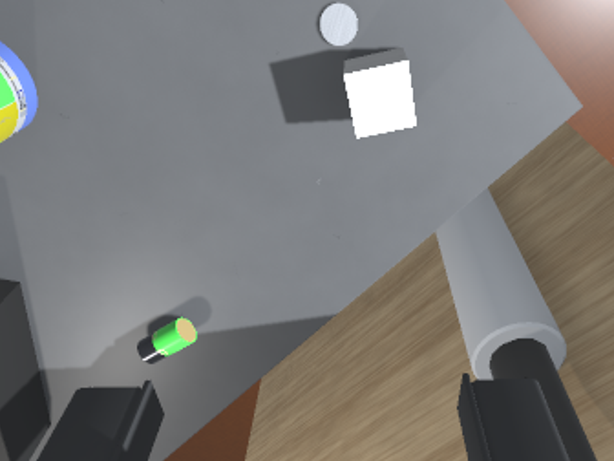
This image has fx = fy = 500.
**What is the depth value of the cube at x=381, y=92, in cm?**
32.4 cm

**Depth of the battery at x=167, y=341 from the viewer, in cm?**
45.9 cm

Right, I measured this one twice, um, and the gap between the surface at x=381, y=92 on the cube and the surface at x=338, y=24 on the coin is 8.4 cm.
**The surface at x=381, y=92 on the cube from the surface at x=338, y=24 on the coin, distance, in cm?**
8.4 cm

